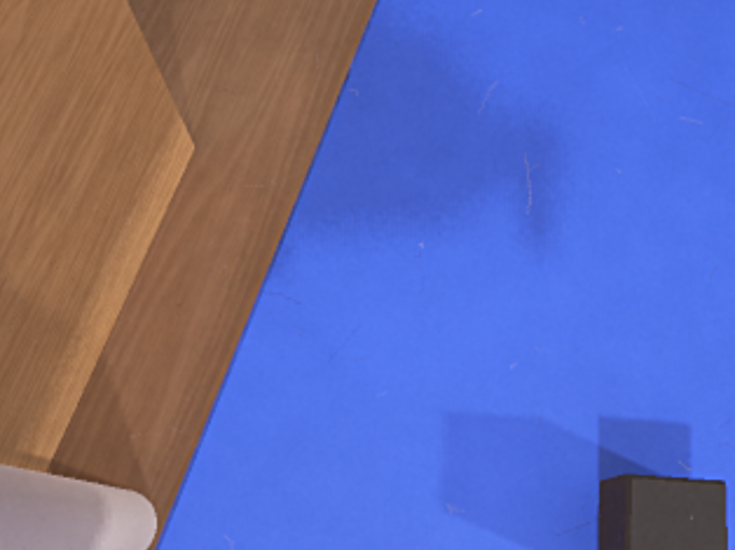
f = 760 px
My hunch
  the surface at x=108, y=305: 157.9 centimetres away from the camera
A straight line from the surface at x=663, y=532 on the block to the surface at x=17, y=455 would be 85.3 centimetres long.
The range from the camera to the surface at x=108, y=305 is 103.4 centimetres.
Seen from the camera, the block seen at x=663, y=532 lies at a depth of 23.1 centimetres.
